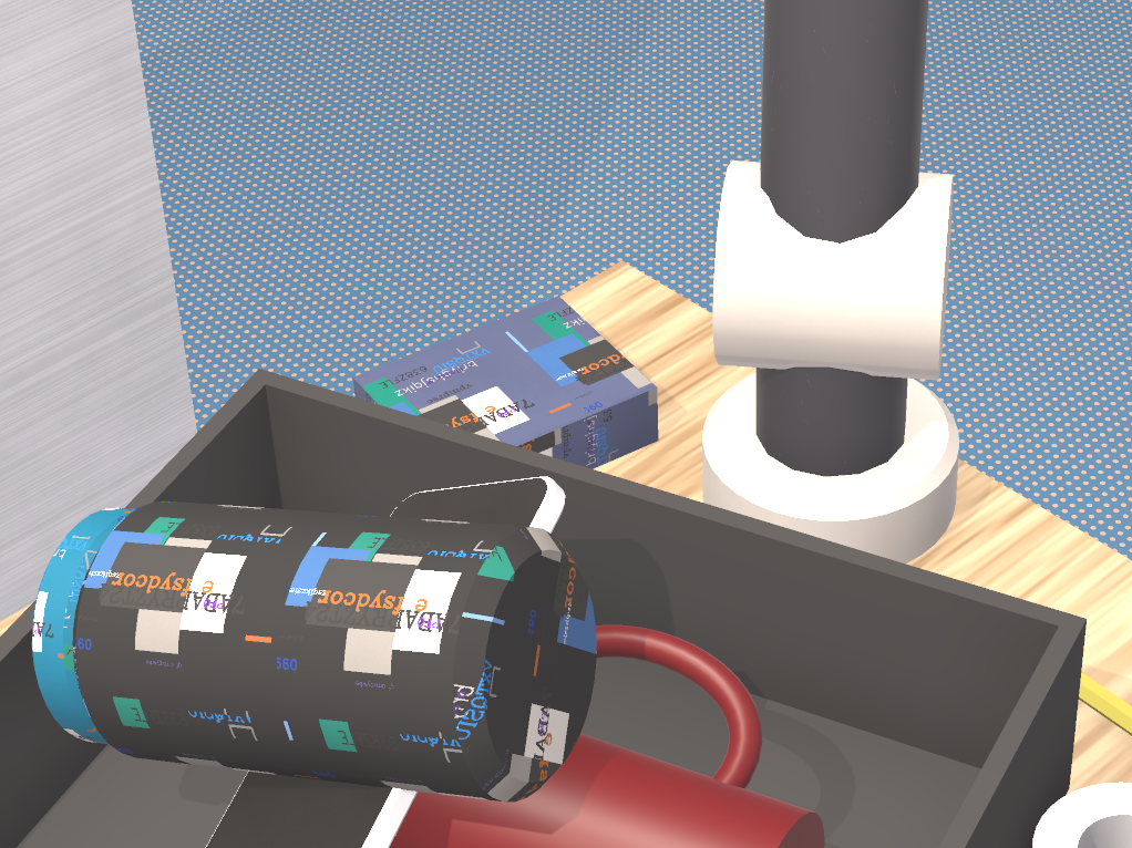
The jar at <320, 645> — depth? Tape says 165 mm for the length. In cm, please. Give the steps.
Real span = 16.5 cm, as given
Edges: (33, 629), (595, 669)
Apparent span = √((595 - 33)² + (669 - 629)²) = 563 px
Focal length ≈ 2820 px
Distance from the camera = focal length · real span / apparent span = 2820 · 16.5 / 563 = 82.6 cm
